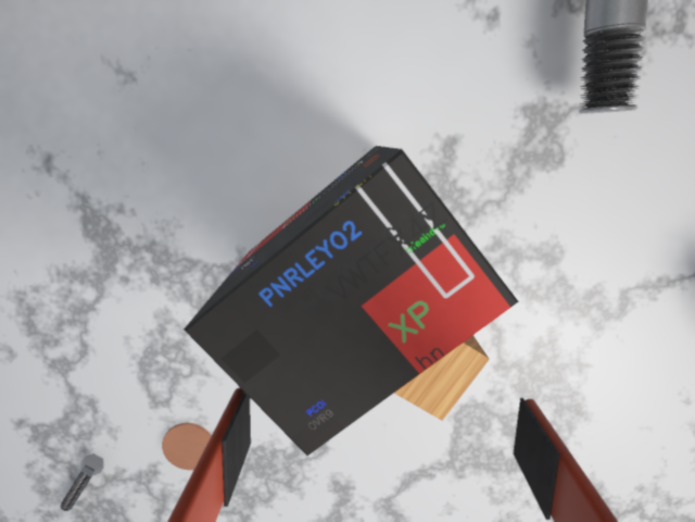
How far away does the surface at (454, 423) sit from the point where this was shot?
It's roughly 23.3 centimeters from the lens.
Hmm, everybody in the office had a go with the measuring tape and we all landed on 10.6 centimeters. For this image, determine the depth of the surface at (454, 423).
Using the given value, 10.6 centimeters.
